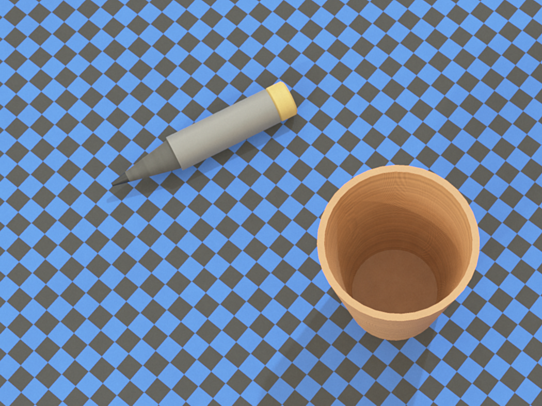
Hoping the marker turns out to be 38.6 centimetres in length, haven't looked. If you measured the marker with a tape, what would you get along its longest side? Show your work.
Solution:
Distance ≈ 58.6 cm
Endpoints: (111, 184), (291, 96)
Span in the image = sqrt((291 - 111)^2 + (184 - 96)^2) = 200 px
Focal length ≈ 1160 px
Real span = distance * span in the image / focal length = 58.6 * 200 / 1160 = 10.1 cm
